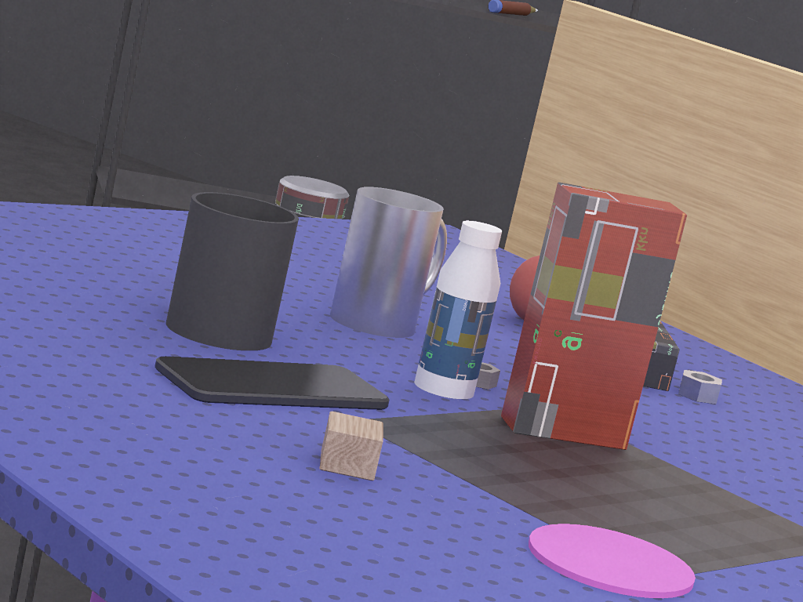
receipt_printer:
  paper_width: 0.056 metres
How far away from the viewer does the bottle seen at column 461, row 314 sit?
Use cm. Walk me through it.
Actual size ≈ 13.2 cm
Endpoints: (442, 396), (482, 223)
Size in the image = sqrt((482 - 442)^2 + (396 - 223)^2) = 178 px
Focal length ≈ 2200 px
Distance = focal length * actual size / size in the image = 2200 * 13.2 / 178 = 163.1 cm
